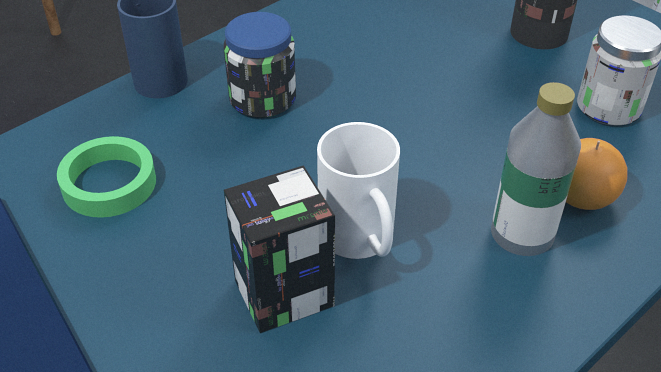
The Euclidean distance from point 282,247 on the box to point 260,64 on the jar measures 29.3 cm.
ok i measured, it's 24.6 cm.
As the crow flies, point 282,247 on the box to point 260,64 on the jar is 24.6 cm.
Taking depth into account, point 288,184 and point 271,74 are 20.7 cm apart.
